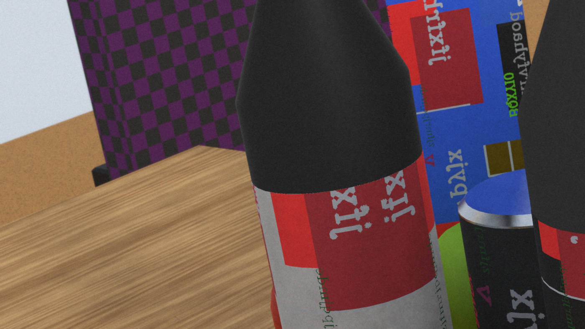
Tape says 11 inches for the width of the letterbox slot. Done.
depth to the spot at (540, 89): 18 inches
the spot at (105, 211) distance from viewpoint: 44 inches
